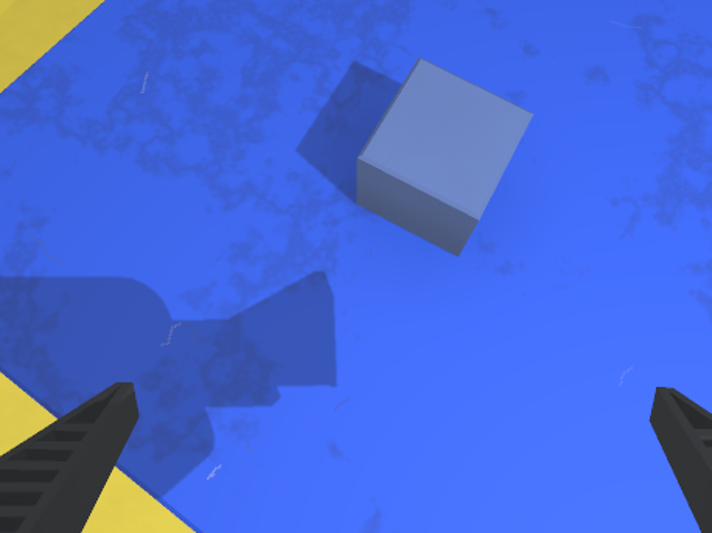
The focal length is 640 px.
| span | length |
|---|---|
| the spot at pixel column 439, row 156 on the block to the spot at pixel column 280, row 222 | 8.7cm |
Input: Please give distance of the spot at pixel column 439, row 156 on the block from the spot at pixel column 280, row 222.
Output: 8.7cm.
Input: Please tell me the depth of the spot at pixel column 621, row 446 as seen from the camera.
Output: 27.2cm.
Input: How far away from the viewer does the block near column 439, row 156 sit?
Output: 24.8cm.
